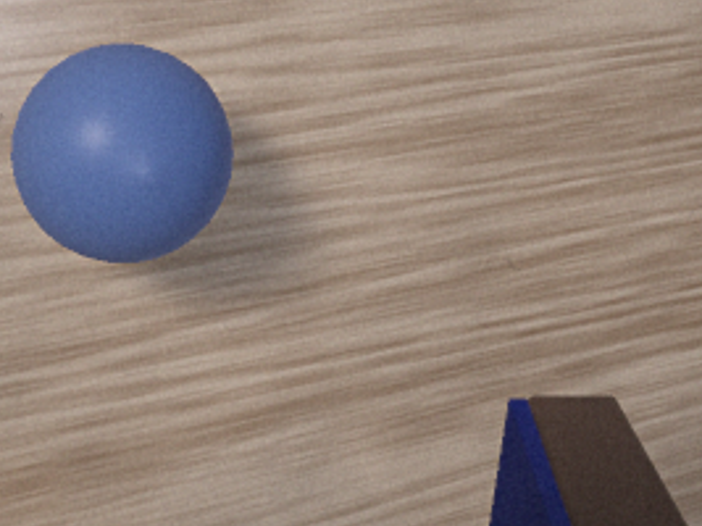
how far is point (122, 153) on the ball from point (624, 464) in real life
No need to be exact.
9 cm.
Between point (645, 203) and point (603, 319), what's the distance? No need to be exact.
3 cm.
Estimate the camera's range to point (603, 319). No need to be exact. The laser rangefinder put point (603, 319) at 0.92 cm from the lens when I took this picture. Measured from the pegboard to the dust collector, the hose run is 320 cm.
I think there's been a mix-up: it looks like 25 cm, not 0.92 cm.
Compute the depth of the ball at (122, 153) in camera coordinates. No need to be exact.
15 cm.
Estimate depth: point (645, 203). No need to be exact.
24 cm.
